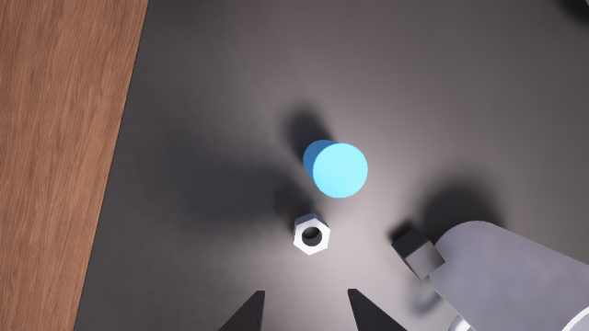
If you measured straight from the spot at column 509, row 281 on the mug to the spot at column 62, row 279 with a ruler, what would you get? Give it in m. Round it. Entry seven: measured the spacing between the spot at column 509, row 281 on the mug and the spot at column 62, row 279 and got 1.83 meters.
1.83
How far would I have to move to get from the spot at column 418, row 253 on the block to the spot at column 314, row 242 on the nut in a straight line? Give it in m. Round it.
0.11
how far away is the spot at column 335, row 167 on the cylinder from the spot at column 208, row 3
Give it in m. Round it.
0.2
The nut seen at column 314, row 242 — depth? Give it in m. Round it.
0.26
